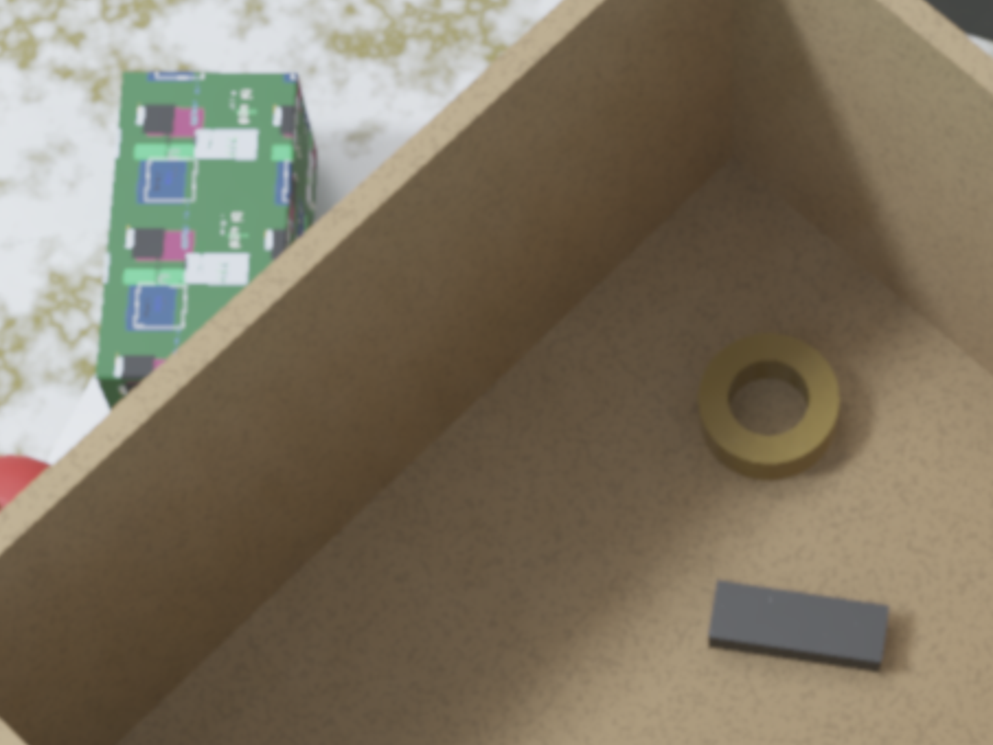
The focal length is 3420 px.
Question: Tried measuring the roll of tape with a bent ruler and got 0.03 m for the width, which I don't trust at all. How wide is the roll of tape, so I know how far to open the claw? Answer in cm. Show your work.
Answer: Depth ≈ 133.3 cm
Opposite edges: (700, 406), (838, 406)
Span in pixels = 838 − 700 = 138 px
Physical span = depth × span in pixels ÷ focal length = 133.3 × 138 ÷ 3420 = 5.4 cm
